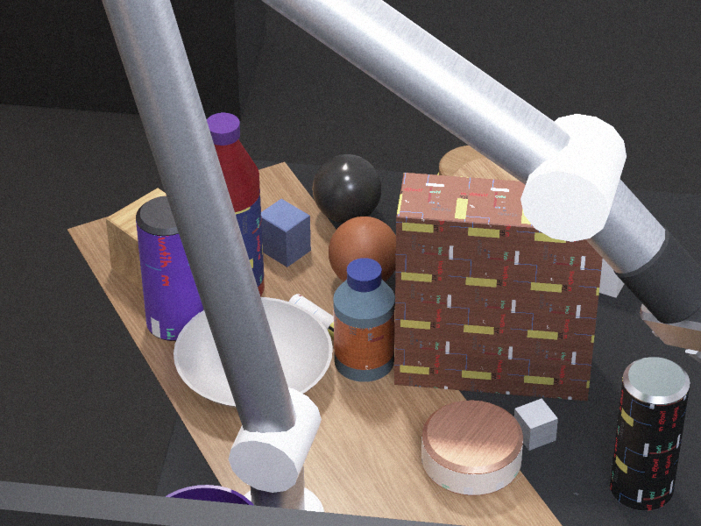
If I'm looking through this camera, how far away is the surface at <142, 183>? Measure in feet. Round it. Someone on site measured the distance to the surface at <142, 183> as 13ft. 13ft
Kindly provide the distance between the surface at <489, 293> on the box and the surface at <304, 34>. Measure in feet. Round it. 8ft
